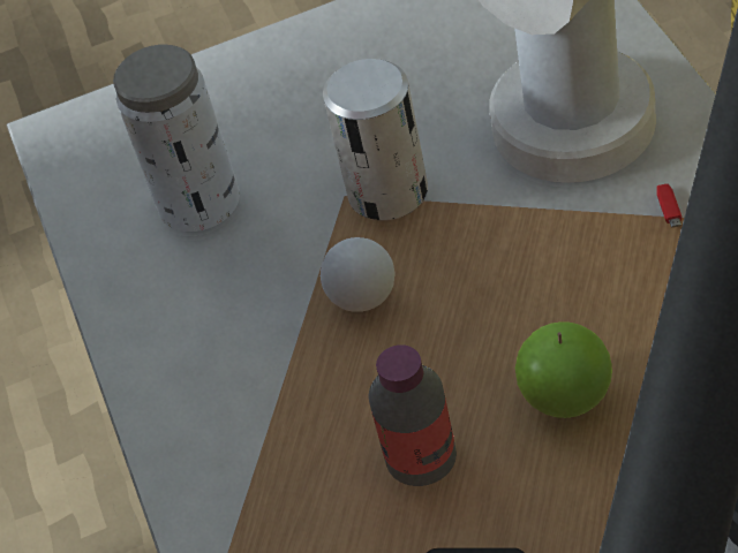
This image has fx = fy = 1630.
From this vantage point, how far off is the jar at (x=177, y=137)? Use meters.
1.251 m
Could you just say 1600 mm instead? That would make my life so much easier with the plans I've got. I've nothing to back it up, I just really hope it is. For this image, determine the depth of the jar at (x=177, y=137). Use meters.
1.251 m
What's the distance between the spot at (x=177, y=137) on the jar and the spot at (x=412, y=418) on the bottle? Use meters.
0.316 m
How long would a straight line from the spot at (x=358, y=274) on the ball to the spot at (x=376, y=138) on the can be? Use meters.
0.107 m
